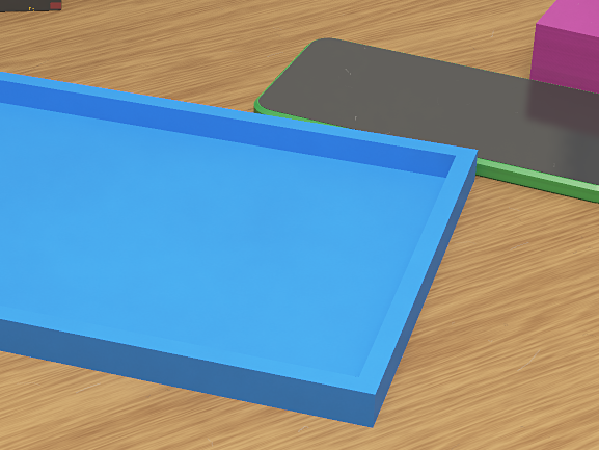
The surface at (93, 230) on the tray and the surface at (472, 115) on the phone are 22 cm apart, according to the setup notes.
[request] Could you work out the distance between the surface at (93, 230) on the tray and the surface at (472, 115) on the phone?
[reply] Straight line: 22 cm.
